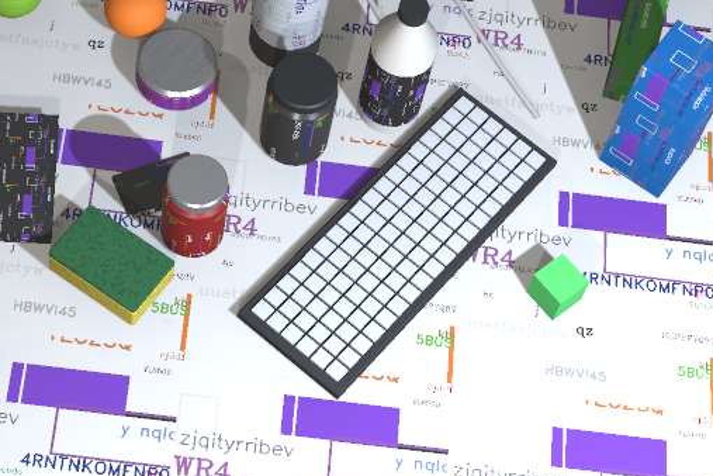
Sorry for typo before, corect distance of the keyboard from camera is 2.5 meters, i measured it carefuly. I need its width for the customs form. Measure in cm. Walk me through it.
Depth = 250.0 cm, as given
Edges: (352, 197), (445, 284)
Apparent size = √((445 − 352)² + (284 − 197)²) = 127 px
Focal length ≈ 2090 px
Real size = depth × apparent size / focal length = 250.0 × 127 / 2090 = 15.2 cm
